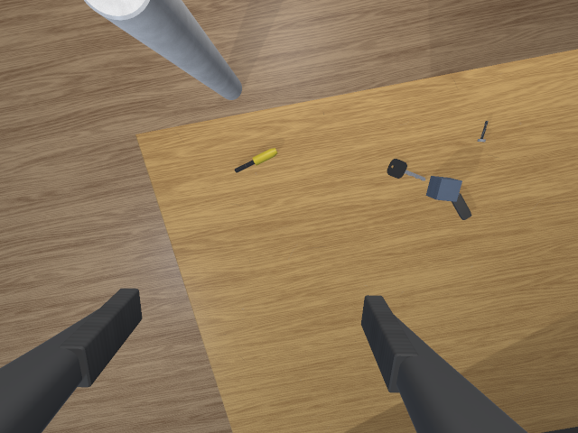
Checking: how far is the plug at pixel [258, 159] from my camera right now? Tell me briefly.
Its depth is about 38.6cm.
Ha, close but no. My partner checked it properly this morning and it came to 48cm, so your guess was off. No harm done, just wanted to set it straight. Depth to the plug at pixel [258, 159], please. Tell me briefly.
That's 48cm.
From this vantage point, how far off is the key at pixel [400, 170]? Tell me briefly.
50.7cm from the camera.
